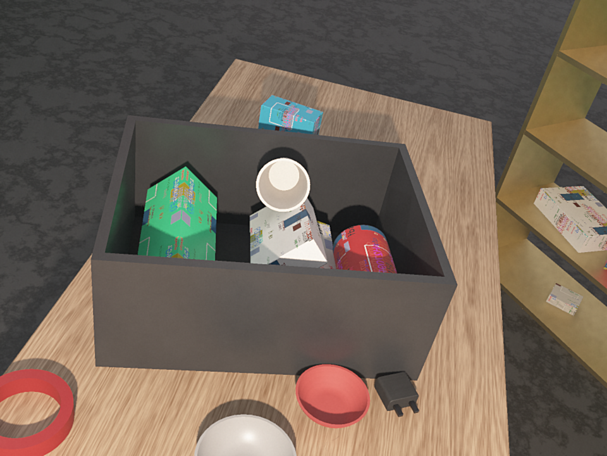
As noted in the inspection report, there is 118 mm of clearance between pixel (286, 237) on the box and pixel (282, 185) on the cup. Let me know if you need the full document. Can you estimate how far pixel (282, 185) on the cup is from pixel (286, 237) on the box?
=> 118 mm
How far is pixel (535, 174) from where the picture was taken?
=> 1515 mm
